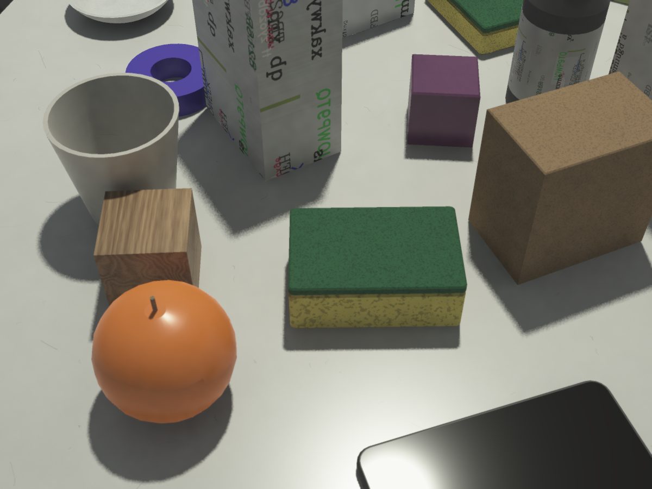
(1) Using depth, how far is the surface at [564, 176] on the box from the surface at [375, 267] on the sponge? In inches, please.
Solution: 4.7
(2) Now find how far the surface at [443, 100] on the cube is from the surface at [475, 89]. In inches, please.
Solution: 0.9
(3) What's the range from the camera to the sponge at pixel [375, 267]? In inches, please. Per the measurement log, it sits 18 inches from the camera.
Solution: 18
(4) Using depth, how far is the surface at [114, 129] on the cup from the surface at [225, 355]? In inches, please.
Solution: 7.7
